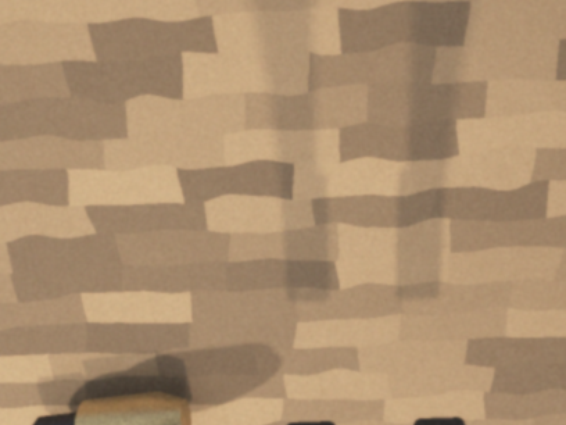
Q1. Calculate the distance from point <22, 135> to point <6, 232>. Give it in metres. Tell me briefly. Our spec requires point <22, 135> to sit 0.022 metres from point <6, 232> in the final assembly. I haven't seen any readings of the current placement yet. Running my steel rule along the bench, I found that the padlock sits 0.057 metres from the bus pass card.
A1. Roughly 0.025 metres in a straight line.

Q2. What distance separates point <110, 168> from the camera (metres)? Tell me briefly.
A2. I'd say 0.15 metres.

